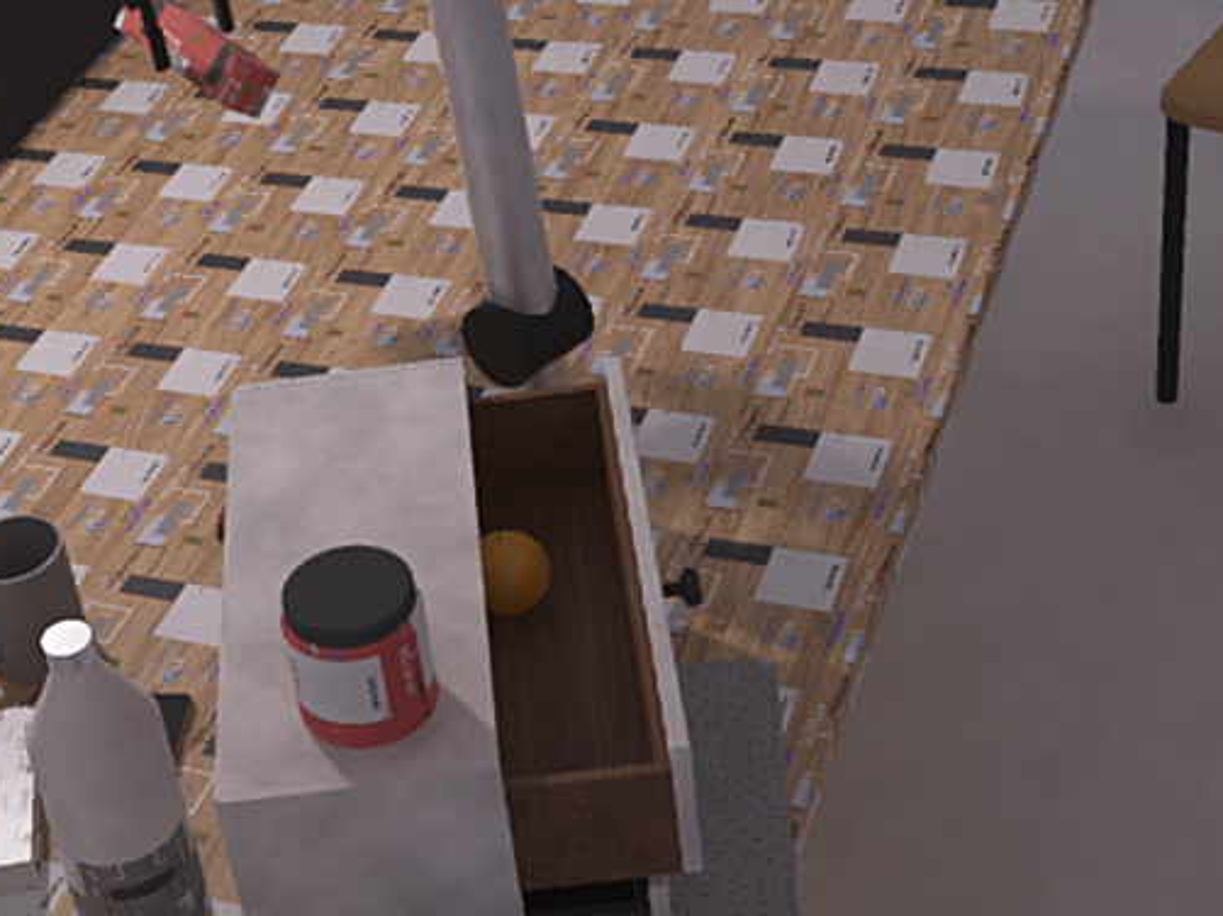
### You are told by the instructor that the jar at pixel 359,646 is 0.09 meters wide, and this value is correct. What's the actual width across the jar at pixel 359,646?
0.09 meters.

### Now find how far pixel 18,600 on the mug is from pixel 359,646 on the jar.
0.57 meters.

